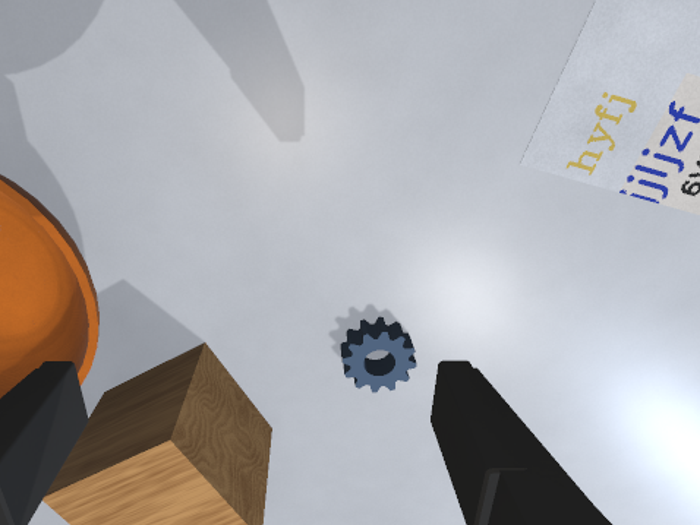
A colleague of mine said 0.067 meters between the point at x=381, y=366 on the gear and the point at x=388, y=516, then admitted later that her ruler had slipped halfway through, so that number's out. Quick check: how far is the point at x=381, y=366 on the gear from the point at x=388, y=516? 0.097 meters
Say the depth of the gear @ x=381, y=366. 0.189 meters
